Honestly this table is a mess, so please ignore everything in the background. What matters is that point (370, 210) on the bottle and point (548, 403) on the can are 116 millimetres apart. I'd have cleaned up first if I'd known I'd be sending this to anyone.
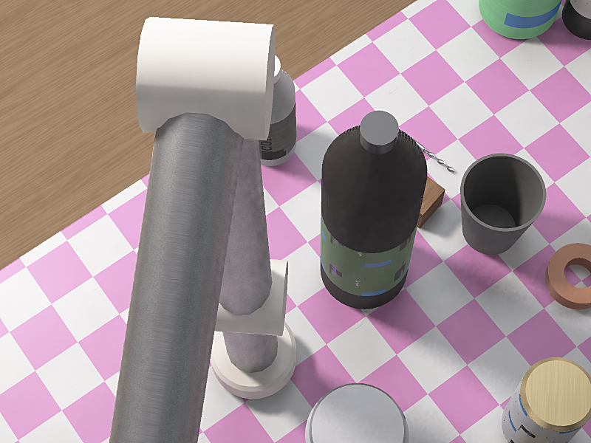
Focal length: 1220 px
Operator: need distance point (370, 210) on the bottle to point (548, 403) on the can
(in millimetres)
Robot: 116 millimetres
